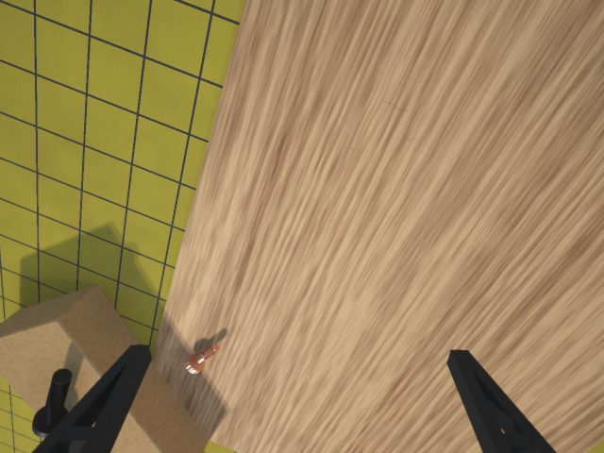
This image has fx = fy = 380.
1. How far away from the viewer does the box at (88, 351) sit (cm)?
Approx. 18 centimeters
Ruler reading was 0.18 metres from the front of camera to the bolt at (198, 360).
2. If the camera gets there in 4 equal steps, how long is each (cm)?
4.5 centimeters
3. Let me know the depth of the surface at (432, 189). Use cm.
Approx. 13 centimeters
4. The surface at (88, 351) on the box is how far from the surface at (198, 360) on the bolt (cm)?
Approx. 4.7 centimeters
